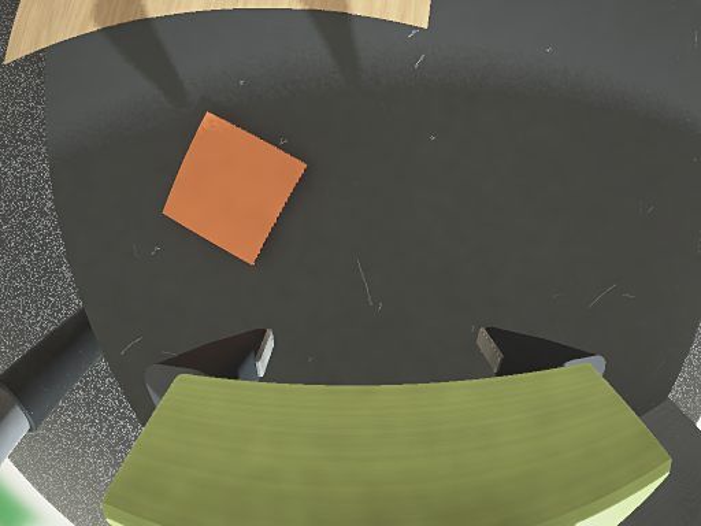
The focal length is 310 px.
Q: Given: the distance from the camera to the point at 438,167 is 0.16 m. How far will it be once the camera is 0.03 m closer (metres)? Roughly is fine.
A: 0.13 m
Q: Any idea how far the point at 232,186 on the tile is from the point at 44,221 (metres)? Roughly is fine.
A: 1.33 m
